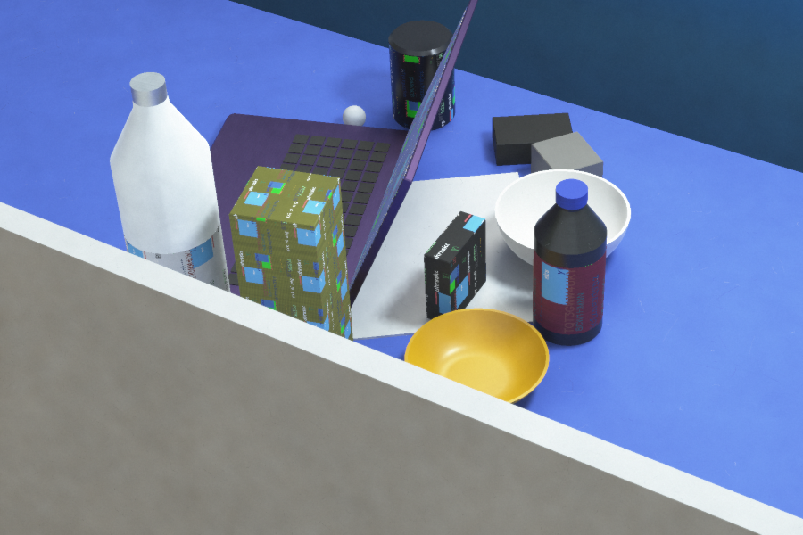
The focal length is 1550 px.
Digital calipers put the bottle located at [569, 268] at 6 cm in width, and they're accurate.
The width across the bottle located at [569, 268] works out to 6 cm.
